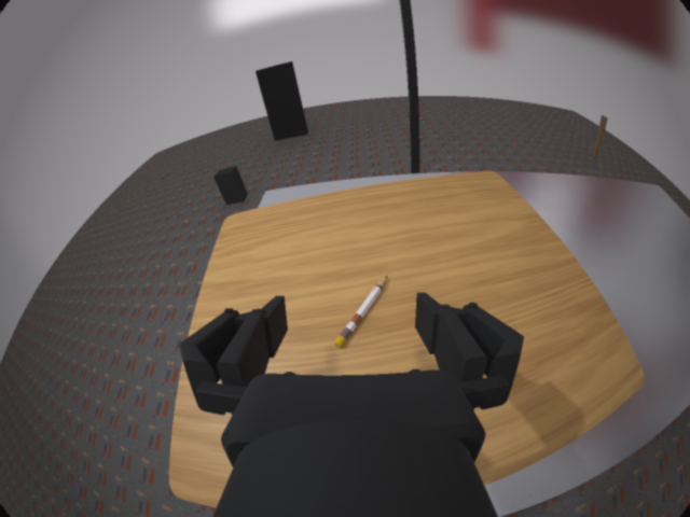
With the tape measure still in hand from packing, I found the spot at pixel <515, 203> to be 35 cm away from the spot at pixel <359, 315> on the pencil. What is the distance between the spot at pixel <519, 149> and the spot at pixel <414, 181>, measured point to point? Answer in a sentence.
The distance from the spot at pixel <519, 149> to the spot at pixel <414, 181> is 268.1 cm.
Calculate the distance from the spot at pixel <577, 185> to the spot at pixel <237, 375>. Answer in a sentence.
As the crow flies, the spot at pixel <577, 185> to the spot at pixel <237, 375> is 68.8 cm.
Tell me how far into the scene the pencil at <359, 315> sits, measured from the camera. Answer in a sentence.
Along the camera's viewing axis, the pencil at <359, 315> is 28.5 cm out.
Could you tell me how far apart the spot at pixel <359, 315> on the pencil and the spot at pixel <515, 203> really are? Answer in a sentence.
Taking depth into account, the spot at pixel <359, 315> on the pencil and the spot at pixel <515, 203> are 35 cm apart.
